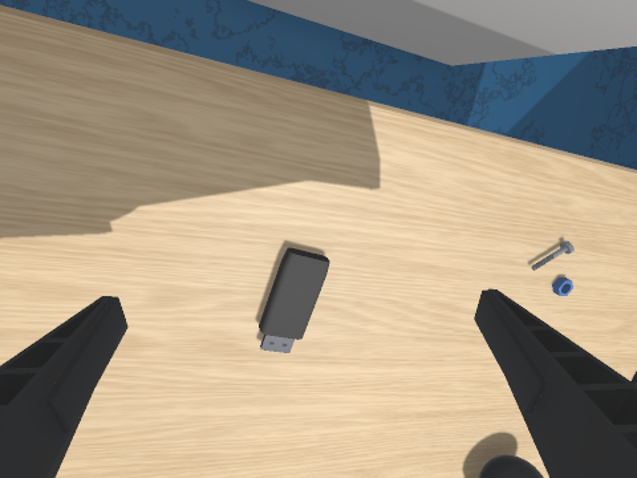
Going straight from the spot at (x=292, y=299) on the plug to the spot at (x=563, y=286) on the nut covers 16.6 centimeters.
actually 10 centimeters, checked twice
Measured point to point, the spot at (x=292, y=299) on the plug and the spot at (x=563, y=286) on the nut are 10 centimeters apart.
